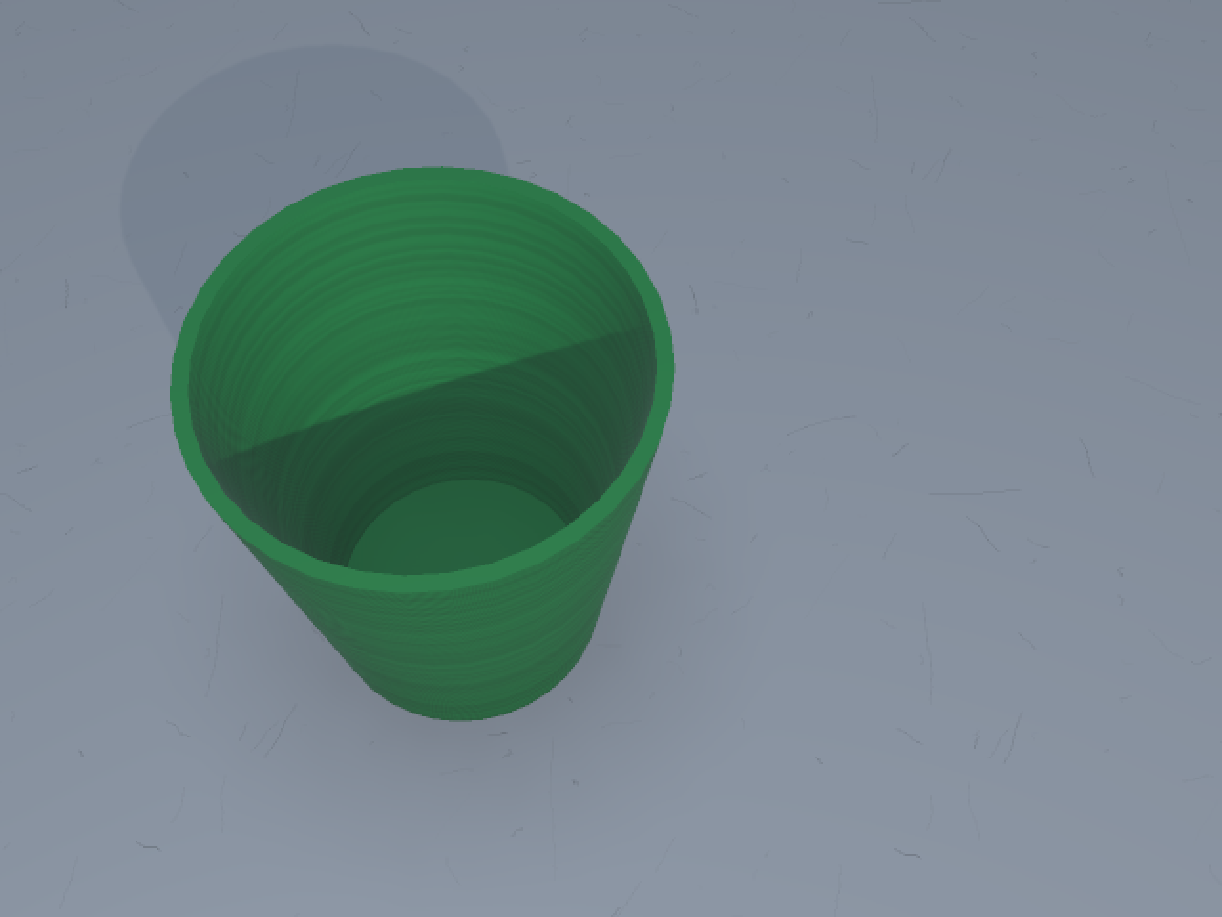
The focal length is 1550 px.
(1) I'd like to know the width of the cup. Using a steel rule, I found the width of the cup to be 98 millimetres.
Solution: The cup measures 98 millimetres across.
